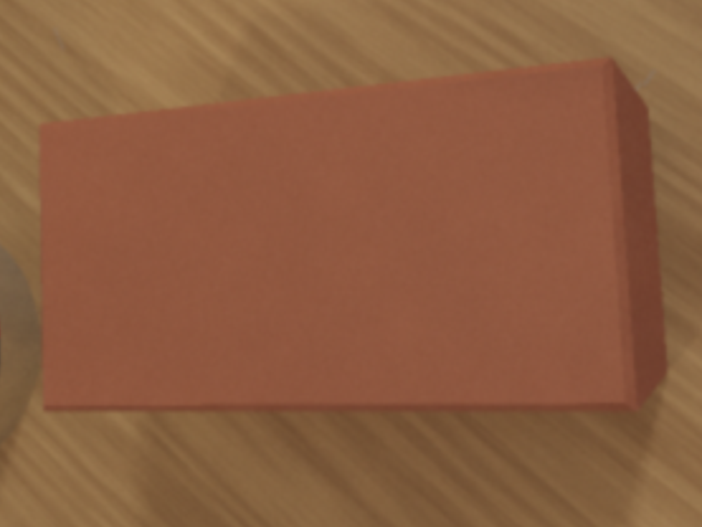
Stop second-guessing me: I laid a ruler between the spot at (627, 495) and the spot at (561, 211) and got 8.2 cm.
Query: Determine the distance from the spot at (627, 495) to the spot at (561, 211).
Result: 8.2 cm
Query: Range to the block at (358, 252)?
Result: approx. 17 cm
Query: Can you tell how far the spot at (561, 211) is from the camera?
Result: approx. 15.8 cm
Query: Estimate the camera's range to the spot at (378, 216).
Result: approx. 16.9 cm
